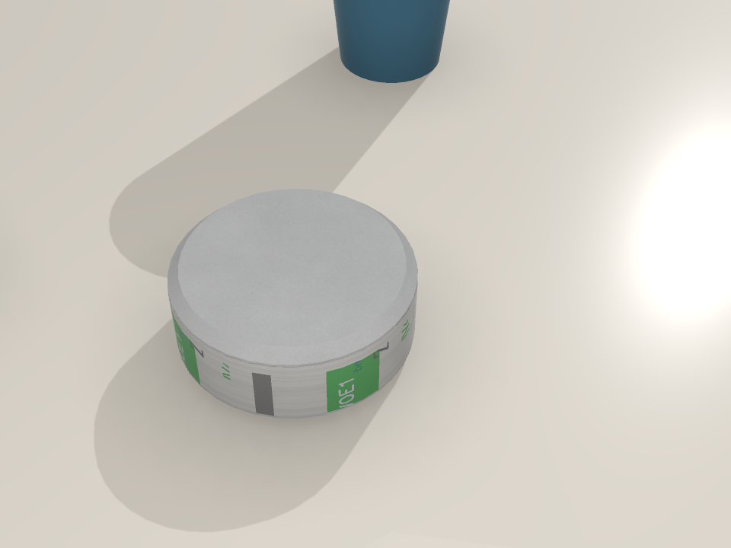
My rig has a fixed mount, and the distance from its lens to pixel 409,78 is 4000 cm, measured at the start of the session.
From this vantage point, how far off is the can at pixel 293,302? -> Roughly 33 cm
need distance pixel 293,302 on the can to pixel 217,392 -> Roughly 4 cm
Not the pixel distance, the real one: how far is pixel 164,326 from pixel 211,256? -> Roughly 4.1 cm
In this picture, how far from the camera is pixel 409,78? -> 4000 cm can't be right. It looks like about 48.2 cm.
